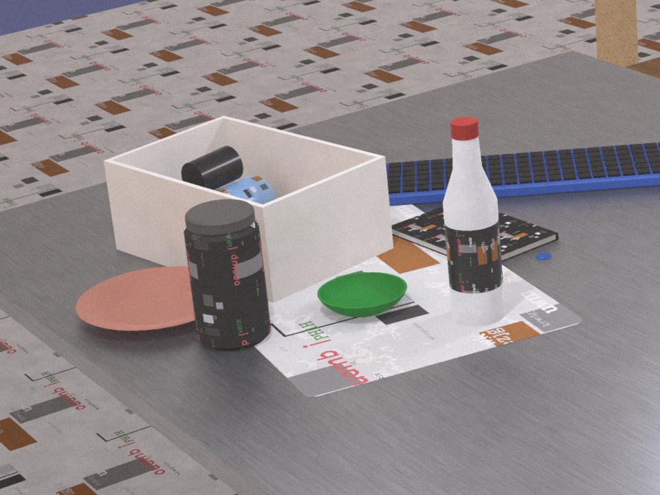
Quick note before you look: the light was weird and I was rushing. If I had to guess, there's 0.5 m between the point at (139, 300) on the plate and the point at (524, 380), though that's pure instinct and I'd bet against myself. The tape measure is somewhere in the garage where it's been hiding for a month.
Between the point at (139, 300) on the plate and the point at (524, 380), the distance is 0.52 m.
